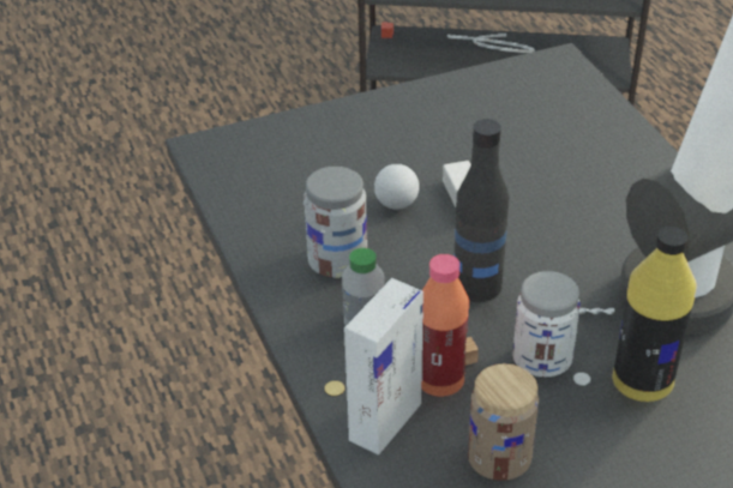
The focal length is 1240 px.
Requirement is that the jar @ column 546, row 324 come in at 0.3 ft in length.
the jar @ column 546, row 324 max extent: 0.4 ft
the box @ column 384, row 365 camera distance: 4.1 ft
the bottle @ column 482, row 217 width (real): 0.2 ft
